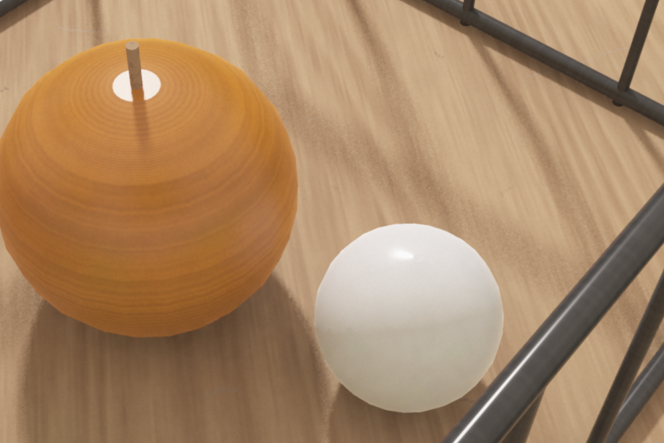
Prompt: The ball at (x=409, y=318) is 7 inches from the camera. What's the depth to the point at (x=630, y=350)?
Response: Around 6 inches.

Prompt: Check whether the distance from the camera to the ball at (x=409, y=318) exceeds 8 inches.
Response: No.

